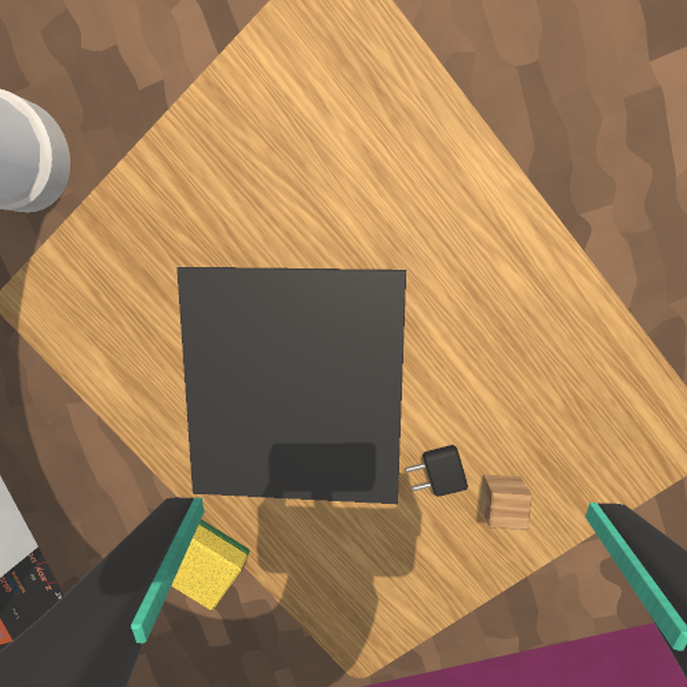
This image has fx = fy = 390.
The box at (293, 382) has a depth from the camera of 0.294 m.
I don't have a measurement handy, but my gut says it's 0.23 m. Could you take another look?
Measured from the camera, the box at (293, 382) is 0.294 m away.
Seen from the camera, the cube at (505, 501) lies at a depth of 0.319 m.
